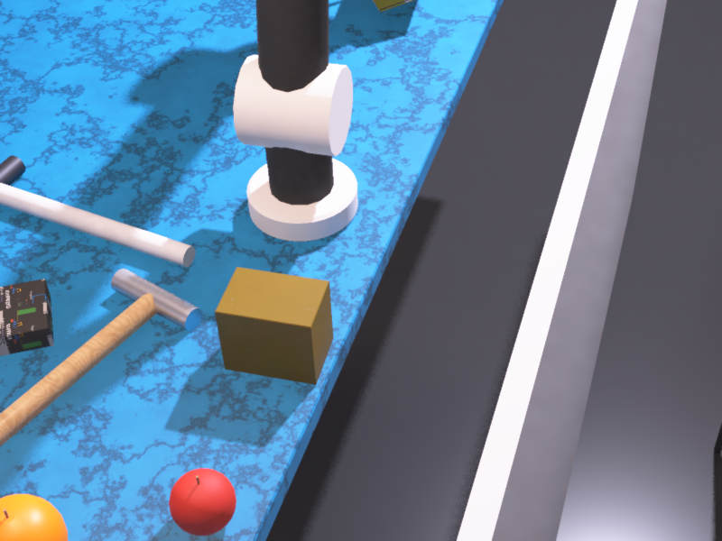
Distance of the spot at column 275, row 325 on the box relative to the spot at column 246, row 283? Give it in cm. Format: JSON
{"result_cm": 6.3}
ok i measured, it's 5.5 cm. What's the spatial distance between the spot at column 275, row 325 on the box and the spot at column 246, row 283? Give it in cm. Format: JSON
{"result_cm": 5.5}
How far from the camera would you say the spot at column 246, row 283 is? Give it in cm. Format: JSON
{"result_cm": 97.4}
